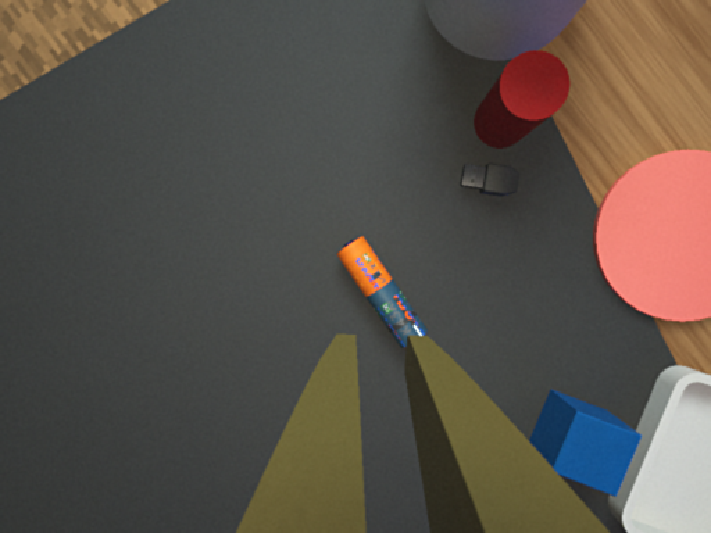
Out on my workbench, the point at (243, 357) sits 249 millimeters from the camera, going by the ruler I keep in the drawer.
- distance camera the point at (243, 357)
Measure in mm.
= 249
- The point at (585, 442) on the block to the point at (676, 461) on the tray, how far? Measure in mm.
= 77
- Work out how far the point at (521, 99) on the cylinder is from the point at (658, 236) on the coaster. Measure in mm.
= 119
